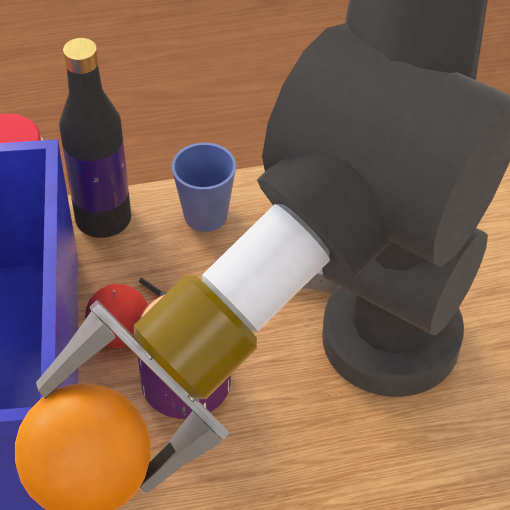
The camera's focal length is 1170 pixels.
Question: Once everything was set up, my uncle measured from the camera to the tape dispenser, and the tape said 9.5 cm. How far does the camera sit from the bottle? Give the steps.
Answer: Actual span ≈ 5.9 cm
Edges: (61, 141), (121, 134)
Apparent span = √((121 - 61)² + (141 - 134)²) = 60 px
Distance from the camera = focal length × actual span / apparent span = 1170 × 5.9 / 60 = 115.0 cm
